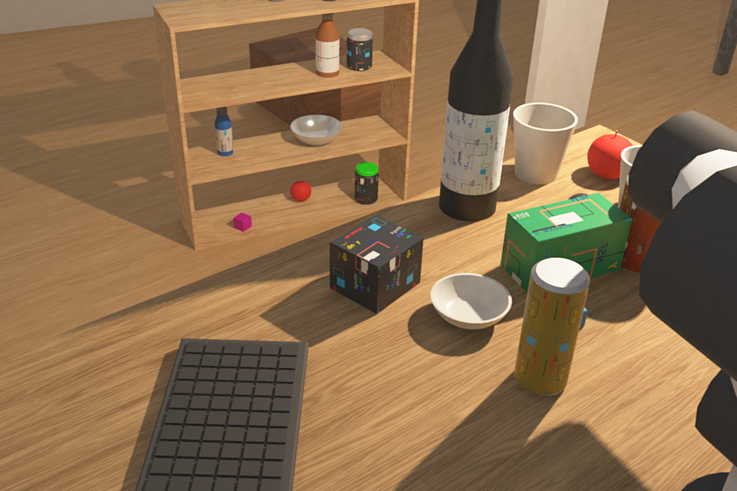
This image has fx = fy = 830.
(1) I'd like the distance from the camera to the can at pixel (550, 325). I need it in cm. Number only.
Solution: 75.6
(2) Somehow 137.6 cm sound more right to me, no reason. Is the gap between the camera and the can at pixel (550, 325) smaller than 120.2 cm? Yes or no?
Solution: yes
